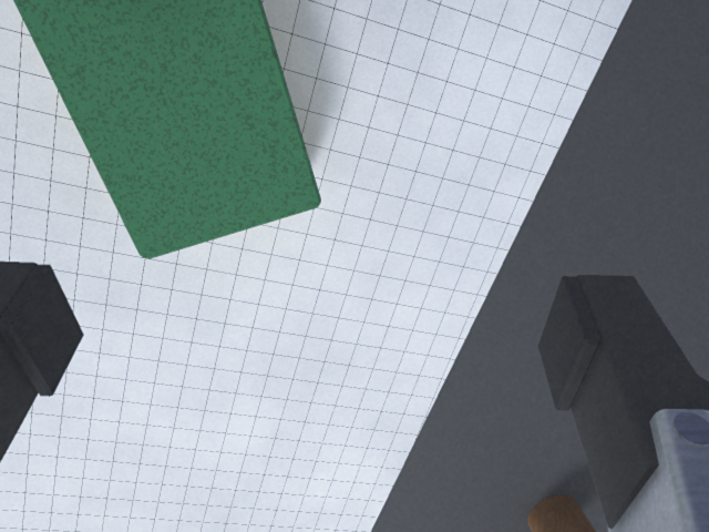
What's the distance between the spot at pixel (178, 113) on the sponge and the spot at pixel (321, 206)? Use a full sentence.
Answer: The spot at pixel (178, 113) on the sponge and the spot at pixel (321, 206) are 69 mm apart.
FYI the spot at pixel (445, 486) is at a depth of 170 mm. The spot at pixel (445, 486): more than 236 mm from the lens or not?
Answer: no
